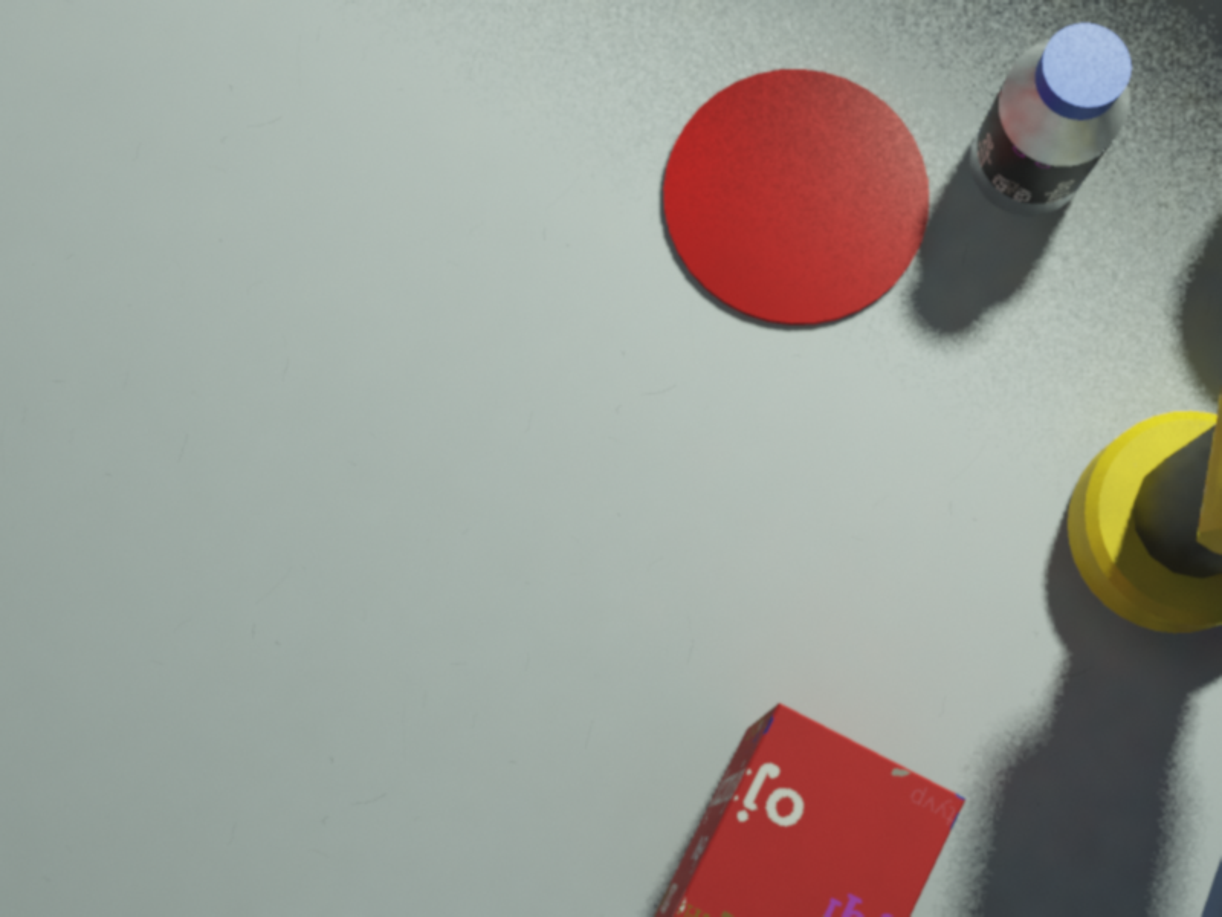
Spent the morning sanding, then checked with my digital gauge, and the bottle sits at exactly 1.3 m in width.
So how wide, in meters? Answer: About 0.043 m, going by the photo. Is 1.3 m a typo?
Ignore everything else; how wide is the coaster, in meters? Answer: 0.102 m.
